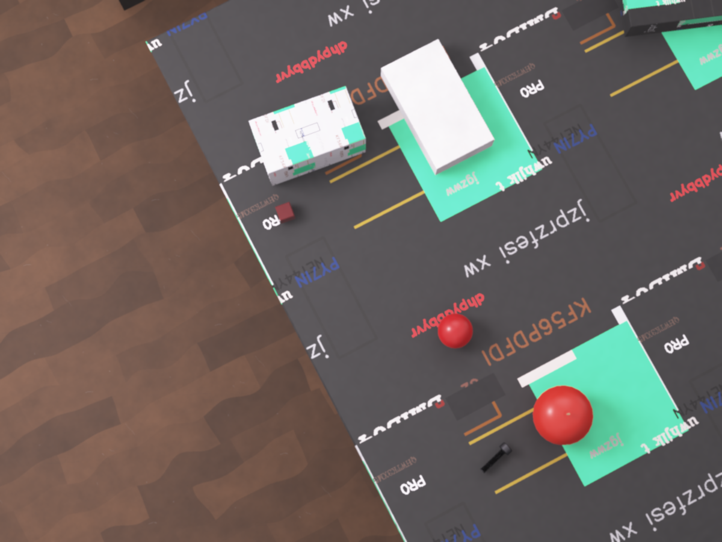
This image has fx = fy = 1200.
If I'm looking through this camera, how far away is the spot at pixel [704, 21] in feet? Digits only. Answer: 5
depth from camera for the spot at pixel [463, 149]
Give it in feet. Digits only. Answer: 4.9
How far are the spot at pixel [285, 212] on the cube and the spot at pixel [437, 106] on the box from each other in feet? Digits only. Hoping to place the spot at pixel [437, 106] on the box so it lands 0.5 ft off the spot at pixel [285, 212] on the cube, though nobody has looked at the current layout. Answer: 0.8
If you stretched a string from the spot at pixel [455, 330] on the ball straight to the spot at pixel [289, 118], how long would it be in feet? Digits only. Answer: 1.1
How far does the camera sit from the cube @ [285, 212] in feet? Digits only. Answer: 4.9
